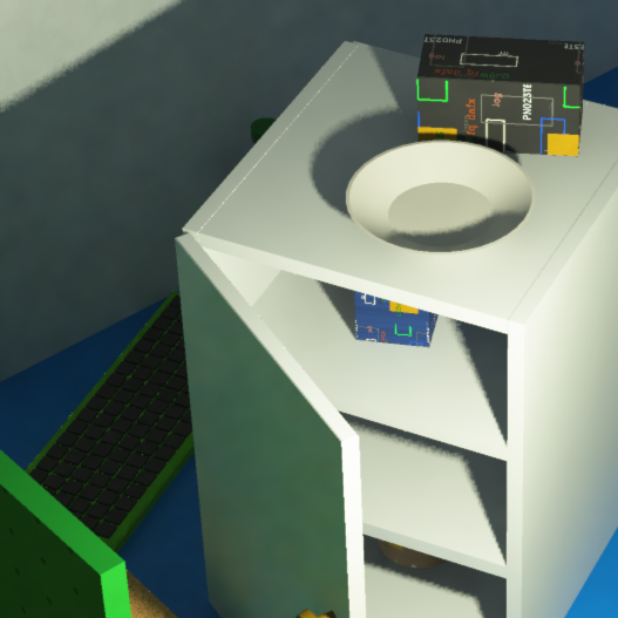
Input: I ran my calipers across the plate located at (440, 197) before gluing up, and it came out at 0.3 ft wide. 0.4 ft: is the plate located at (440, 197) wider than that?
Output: No.
